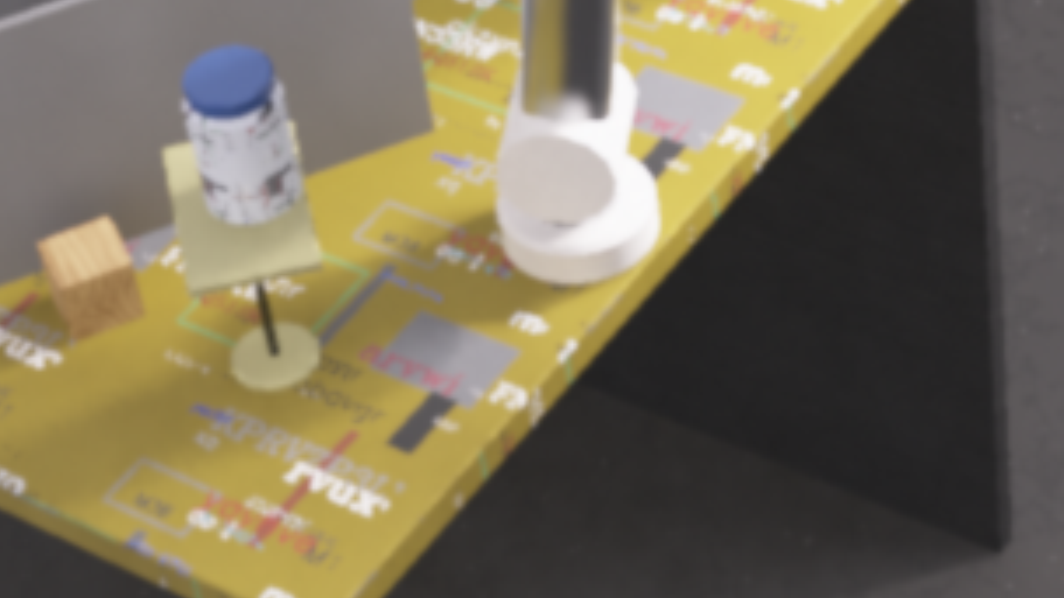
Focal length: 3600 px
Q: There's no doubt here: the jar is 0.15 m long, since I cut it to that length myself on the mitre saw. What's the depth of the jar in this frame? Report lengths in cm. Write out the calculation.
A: Actual span ~ 15.0 cm (as stated)
Edges: (222, 51), (261, 222)
Span in the image = sqrt((261 - 222)**2 + (222 - 51)**2) = 175 px
Depth = focal length * actual span / span in the image = 3600 * 15.0 / 175 = 308.6 cm
